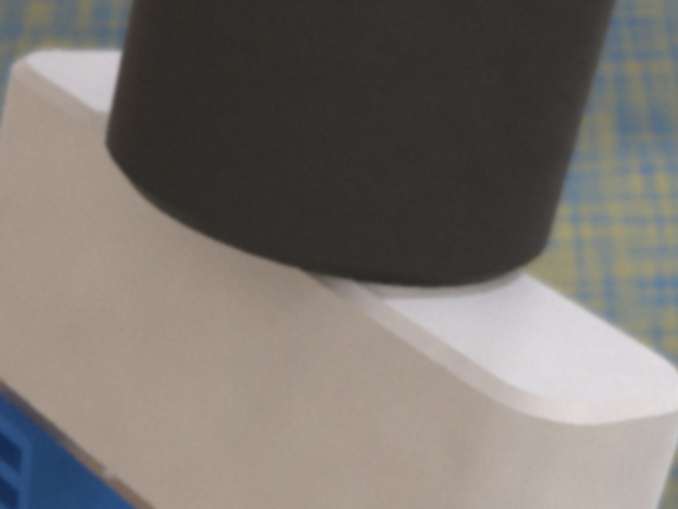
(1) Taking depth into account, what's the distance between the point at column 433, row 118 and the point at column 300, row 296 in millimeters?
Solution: 31
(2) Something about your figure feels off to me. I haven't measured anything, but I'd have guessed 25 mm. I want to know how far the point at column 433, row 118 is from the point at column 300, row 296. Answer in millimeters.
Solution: 31
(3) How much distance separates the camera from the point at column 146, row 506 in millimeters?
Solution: 321
